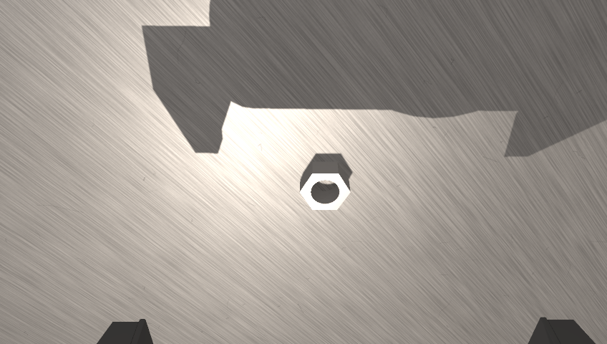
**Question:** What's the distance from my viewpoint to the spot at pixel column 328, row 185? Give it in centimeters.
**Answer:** 17.1 cm

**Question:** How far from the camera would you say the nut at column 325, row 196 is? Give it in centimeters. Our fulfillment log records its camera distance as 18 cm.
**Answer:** 18 cm

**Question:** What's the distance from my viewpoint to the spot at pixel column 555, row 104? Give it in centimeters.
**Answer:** 16.3 cm

